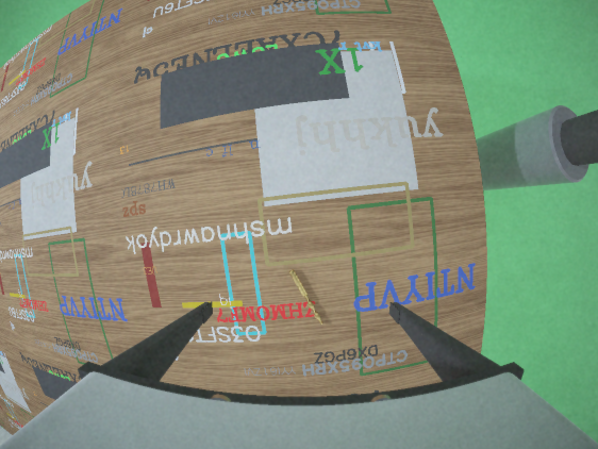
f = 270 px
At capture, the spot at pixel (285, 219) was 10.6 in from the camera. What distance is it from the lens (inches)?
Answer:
10.6 in
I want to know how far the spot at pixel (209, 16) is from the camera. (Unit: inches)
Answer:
10.2 in
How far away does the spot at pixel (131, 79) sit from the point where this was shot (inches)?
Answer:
10.5 in
